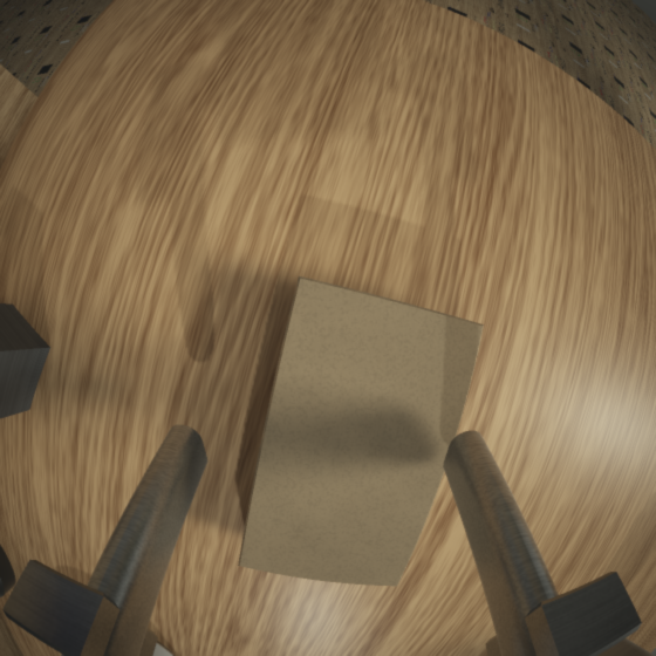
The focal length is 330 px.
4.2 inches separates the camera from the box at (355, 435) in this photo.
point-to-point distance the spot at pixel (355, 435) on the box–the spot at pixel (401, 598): 4.6 inches
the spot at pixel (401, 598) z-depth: 5.2 inches
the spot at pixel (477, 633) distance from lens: 5.3 inches
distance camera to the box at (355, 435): 4.2 inches
